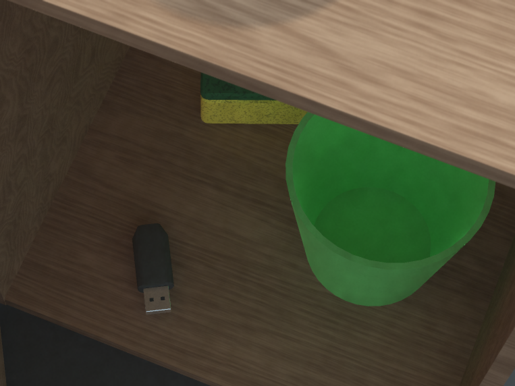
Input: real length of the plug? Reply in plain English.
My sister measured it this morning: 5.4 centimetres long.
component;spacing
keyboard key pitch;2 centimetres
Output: The overall length of the plug works out to 5.4 centimetres.
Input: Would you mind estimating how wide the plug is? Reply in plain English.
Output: The width across the plug works out to 2.1 centimetres.
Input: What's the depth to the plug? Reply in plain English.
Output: The z-distance from the camera to the plug is 84.5 centimetres.
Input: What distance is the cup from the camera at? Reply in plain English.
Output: The distance from the camera to the cup is 86.9 centimetres.
